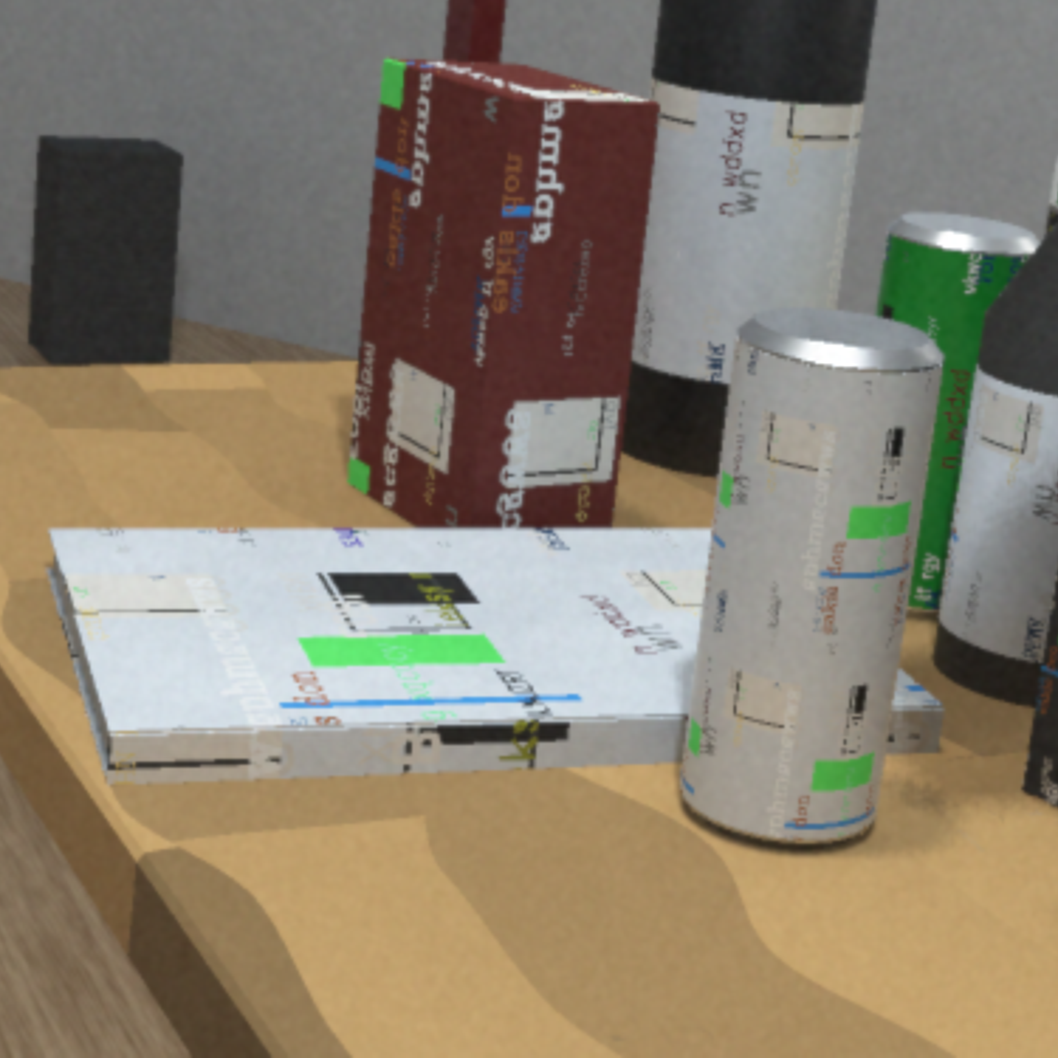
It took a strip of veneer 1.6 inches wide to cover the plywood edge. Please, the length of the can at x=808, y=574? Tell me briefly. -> 5.5 inches, roughly.
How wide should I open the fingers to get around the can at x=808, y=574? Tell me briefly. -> 2 inches or so.
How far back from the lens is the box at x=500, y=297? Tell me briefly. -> Approximately 29.8 inches.
